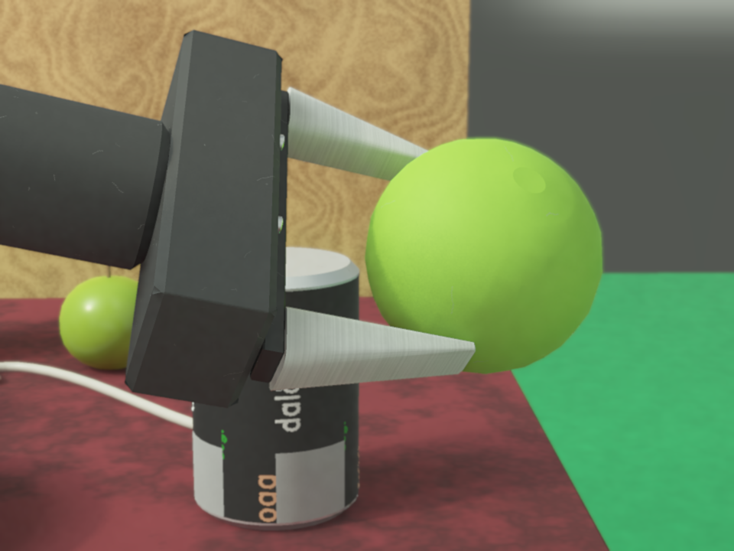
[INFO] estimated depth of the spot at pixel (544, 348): 33.9 cm
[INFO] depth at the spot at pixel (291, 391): 47.1 cm
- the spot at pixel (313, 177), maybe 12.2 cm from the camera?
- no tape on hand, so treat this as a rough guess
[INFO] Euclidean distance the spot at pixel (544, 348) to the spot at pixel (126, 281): 41.9 cm
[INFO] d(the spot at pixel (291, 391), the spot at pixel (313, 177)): 57.5 cm
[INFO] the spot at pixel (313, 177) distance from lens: 103 cm
